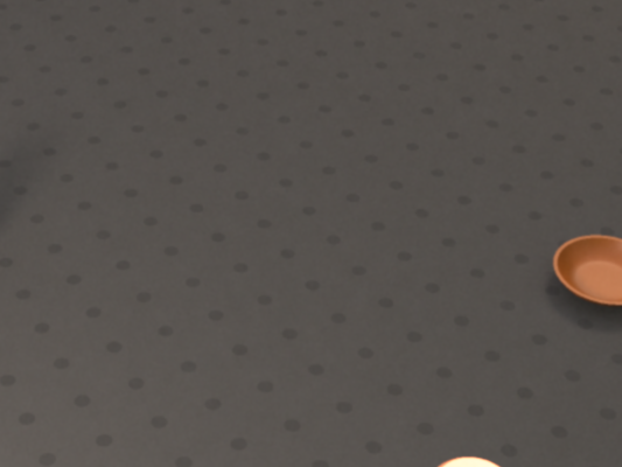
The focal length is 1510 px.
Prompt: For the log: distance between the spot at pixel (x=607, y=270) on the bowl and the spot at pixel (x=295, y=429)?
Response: 32 centimetres

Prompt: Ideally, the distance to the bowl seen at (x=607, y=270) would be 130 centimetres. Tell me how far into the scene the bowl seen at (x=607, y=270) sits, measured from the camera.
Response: 128.1 centimetres

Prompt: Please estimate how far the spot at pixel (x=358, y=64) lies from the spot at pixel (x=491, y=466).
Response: 66.5 centimetres

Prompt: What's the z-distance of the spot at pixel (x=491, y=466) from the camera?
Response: 92.9 centimetres

